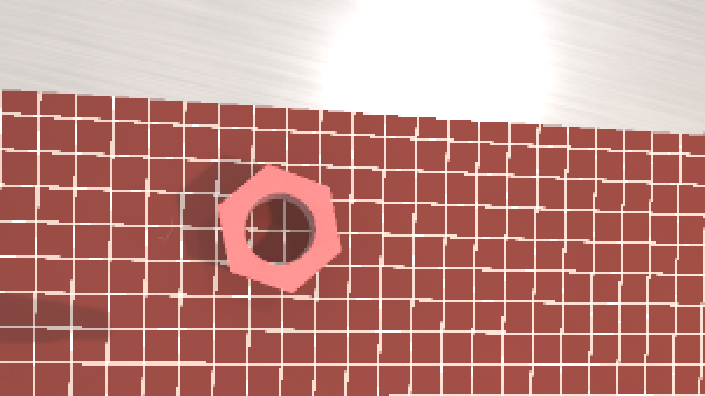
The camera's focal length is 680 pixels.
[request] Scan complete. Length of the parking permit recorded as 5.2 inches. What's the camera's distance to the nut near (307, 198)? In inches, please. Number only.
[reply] 9.2
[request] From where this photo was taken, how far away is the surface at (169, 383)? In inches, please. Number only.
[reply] 9.4
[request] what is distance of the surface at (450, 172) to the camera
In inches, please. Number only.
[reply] 10.4
